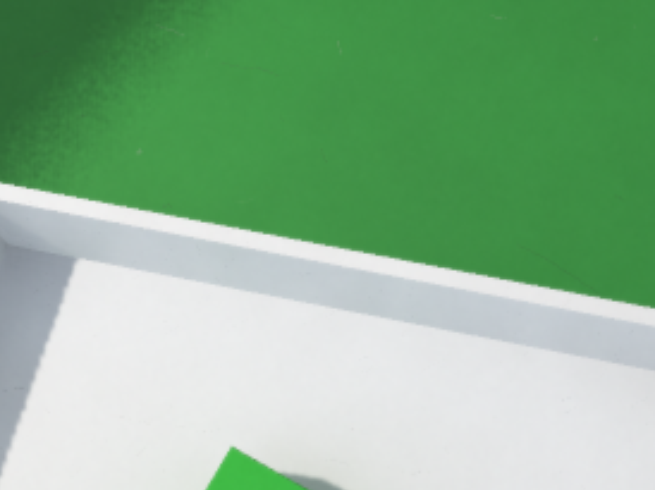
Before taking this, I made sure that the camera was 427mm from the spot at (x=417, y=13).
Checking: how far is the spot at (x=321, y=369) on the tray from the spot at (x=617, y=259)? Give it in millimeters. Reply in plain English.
From the spot at (x=321, y=369) on the tray to the spot at (x=617, y=259) it is 125mm.
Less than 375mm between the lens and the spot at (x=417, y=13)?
no
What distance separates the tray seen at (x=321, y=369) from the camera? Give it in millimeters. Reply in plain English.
Seen from the camera, the tray seen at (x=321, y=369) lies at a depth of 366mm.
